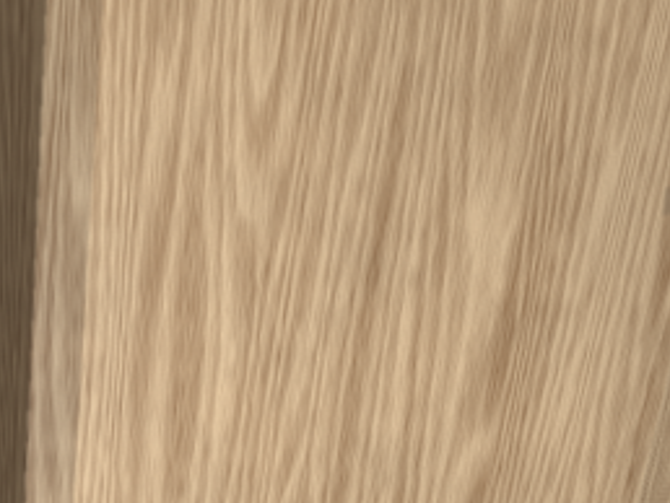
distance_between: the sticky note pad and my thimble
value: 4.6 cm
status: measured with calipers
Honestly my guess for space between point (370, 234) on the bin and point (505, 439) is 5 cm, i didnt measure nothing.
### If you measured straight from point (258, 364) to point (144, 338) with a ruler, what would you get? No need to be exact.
3 cm.

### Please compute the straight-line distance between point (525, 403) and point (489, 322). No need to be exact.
3 cm.

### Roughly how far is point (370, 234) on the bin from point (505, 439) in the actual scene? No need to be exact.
7 cm.

